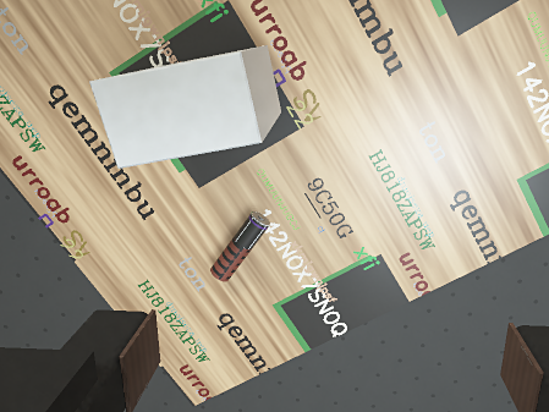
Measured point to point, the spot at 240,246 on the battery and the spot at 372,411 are 16.8 cm apart.
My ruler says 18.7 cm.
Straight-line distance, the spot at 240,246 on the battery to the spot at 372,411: 18.7 cm.
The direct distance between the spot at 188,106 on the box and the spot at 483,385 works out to 32.3 cm.
